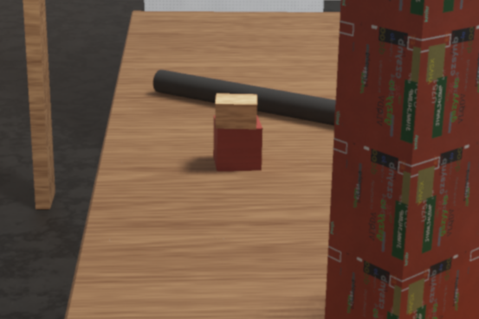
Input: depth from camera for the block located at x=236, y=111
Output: In camera coordinates, the block located at x=236, y=111 has a depth of 77.2 centimetres.
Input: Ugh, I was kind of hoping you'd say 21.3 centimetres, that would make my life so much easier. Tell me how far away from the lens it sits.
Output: The block located at x=236, y=111 is at a depth of 77.2 centimetres.
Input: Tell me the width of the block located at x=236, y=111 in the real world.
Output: For the block located at x=236, y=111, the width is 3.3 centimetres.
